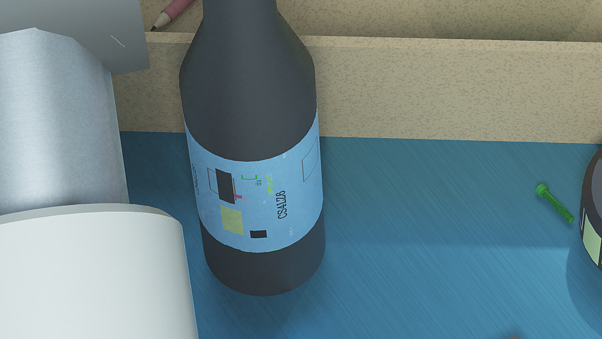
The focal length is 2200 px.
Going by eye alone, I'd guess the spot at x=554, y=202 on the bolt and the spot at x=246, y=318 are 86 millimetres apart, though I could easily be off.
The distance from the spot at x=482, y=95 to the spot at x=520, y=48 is 40 millimetres.
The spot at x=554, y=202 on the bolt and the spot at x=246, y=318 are 162 millimetres apart.
